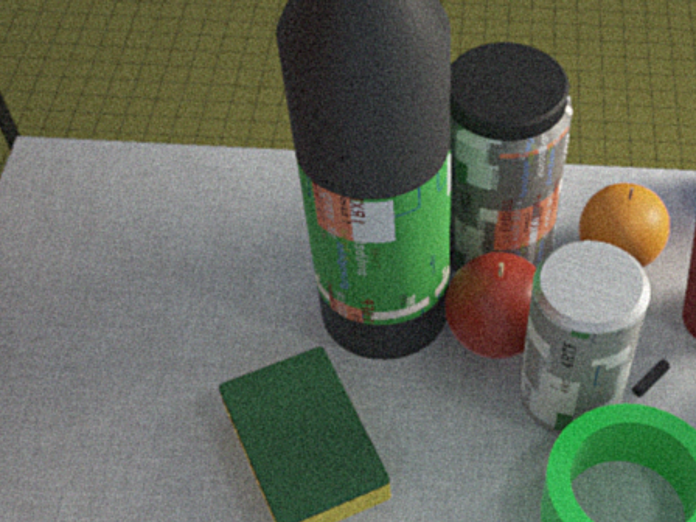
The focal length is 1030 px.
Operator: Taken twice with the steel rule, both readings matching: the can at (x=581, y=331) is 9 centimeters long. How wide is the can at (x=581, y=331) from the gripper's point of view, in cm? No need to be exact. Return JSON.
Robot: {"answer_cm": 5}
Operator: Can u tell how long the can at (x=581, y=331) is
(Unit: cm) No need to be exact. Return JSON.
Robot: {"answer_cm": 9}
